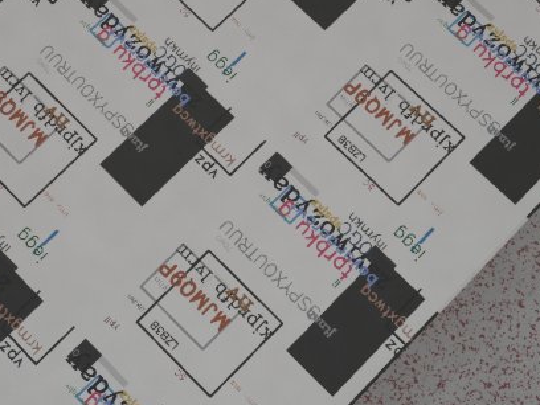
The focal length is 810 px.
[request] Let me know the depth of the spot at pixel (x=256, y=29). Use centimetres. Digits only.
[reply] 21.9
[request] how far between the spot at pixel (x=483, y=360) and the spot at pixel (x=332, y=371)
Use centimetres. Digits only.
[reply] 4.5
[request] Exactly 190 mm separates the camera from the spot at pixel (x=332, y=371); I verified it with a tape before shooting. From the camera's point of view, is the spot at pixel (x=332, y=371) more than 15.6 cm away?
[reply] yes
